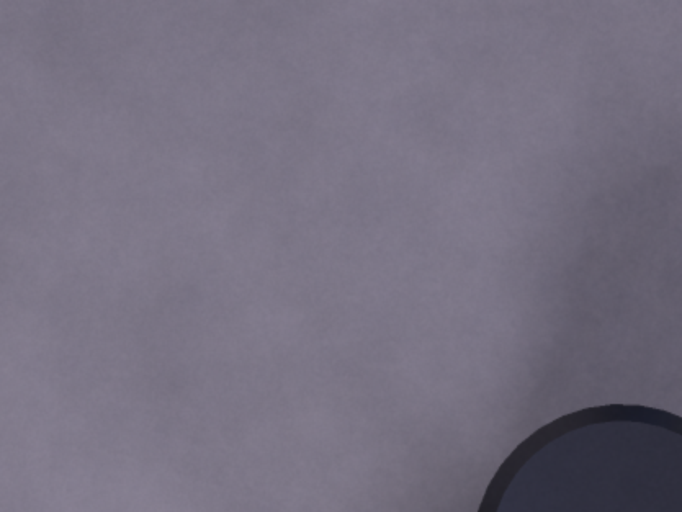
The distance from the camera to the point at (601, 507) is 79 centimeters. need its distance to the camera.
79 centimeters
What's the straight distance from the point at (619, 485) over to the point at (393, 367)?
roughly 15.4 centimeters
